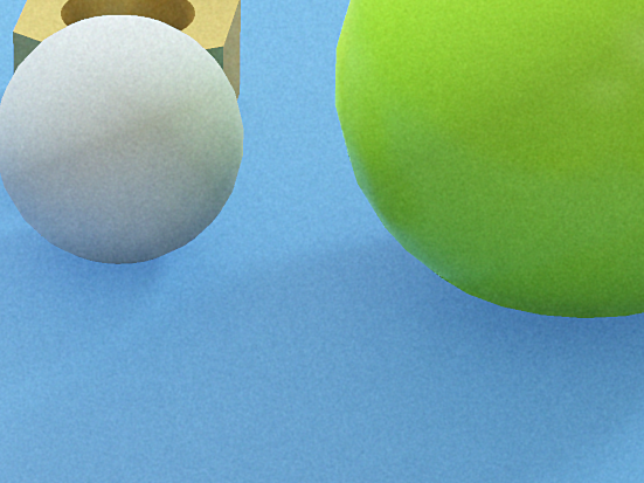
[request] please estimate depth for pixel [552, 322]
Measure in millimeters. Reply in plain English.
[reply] Depth: 713 mm.
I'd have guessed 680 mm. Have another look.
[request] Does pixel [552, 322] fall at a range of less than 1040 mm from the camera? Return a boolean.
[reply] true
